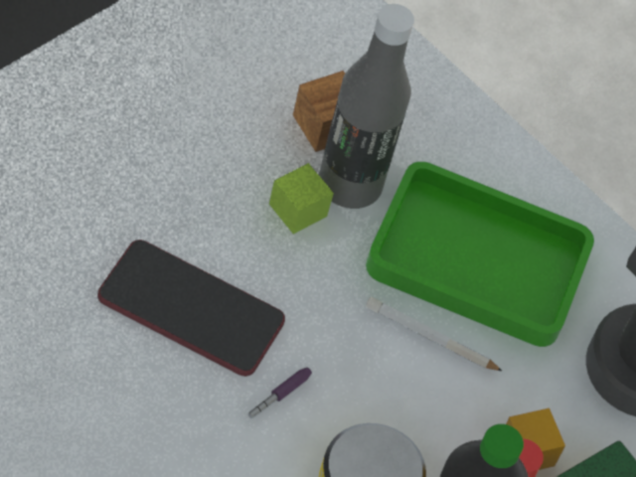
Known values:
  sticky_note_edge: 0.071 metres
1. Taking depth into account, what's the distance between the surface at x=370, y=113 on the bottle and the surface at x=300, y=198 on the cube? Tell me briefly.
Just about 0.11 metres.
